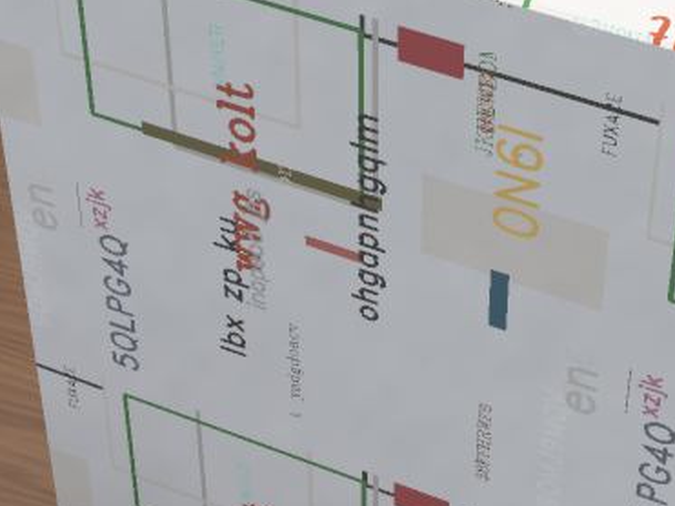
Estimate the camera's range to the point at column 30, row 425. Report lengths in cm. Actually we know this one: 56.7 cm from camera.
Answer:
56.7 cm
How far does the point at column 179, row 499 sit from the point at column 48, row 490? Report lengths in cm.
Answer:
around 8.8 cm
